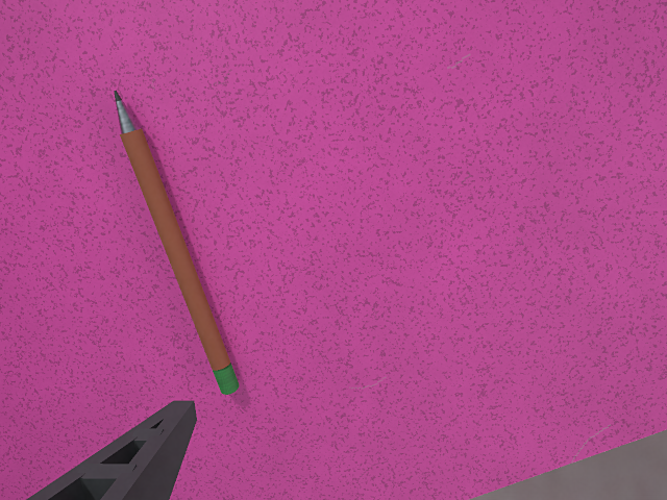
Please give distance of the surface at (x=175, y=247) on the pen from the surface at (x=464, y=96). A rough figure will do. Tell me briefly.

roughly 0.13 m

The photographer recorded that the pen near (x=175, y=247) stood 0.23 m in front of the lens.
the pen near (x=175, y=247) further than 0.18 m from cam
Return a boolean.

true

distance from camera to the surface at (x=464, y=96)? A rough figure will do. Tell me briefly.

0.21 m from the camera.

